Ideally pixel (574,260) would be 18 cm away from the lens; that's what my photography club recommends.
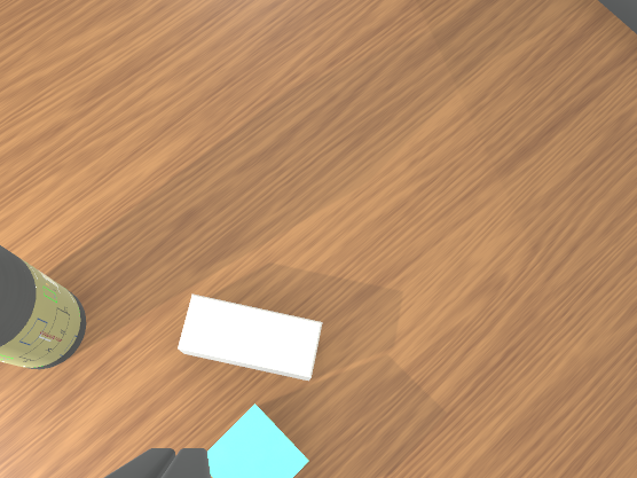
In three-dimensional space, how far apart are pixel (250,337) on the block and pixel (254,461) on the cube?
~8.6 cm.
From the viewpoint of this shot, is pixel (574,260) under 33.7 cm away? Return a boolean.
False
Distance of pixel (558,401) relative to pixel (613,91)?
~28.8 cm.
